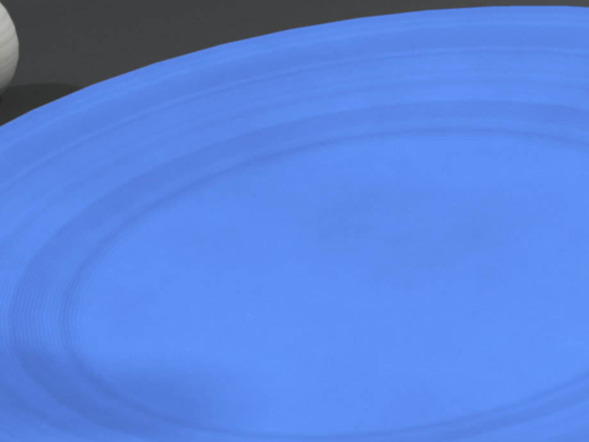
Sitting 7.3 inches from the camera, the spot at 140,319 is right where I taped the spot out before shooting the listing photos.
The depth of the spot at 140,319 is 7.3 inches.
